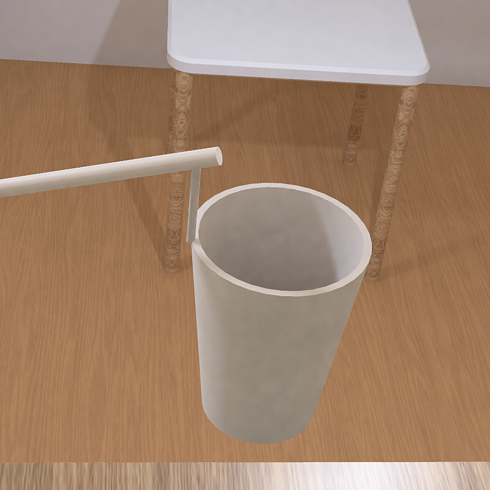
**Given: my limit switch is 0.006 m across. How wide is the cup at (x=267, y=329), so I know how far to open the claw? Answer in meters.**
0.062 m

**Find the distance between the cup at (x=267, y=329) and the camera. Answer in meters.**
0.439 m

